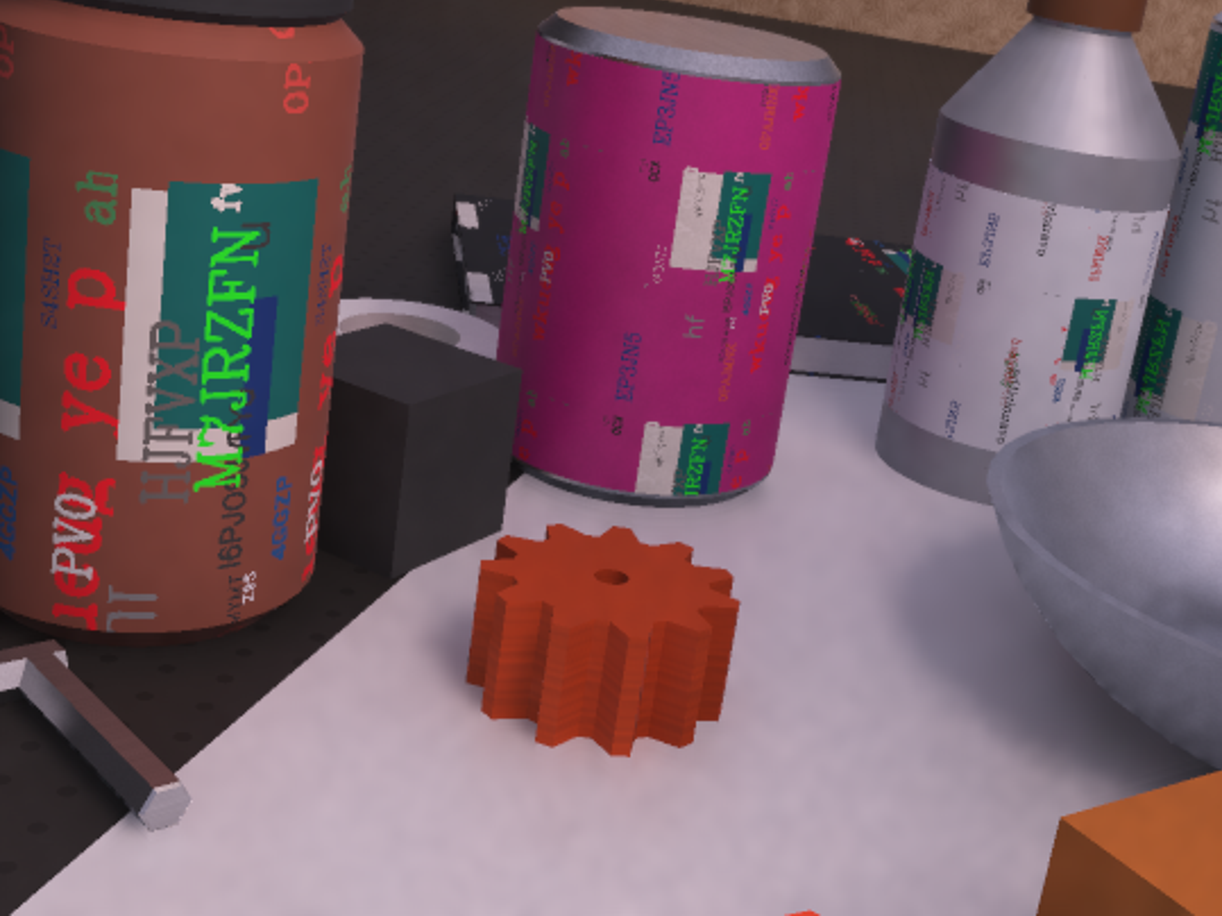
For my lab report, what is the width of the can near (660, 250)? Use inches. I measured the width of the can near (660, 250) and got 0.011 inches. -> It looks closer to 2.8 inches, so I'd double-check that 0.011 inches.
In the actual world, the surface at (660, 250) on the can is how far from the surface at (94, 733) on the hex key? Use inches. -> roughly 6.8 inches
